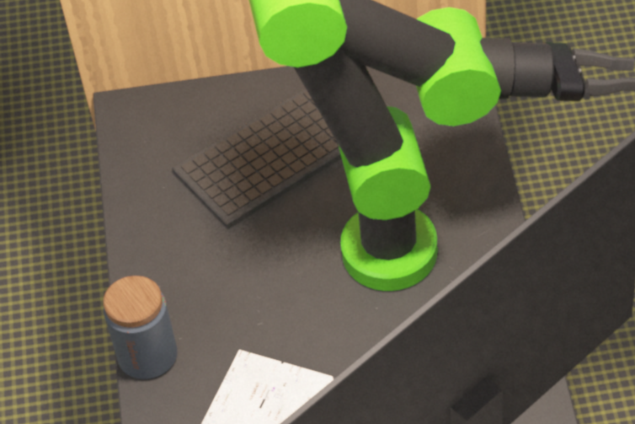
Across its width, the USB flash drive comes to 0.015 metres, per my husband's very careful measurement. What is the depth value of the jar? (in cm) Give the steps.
Real span ≈ 7.4 cm
Edges: (110, 335), (169, 318)
Span in the image = √((169 − 110)² + (335 − 318)²) = 61 px
Focal length ≈ 1800 px
Distance = focal length × real span ÷ span in the image = 1800 × 7.4 ÷ 61 = 218.4 cm
